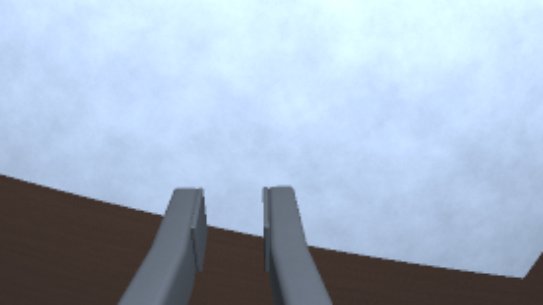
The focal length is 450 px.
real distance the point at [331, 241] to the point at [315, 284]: 536 millimetres
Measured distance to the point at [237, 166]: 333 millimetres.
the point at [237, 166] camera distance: 333 millimetres
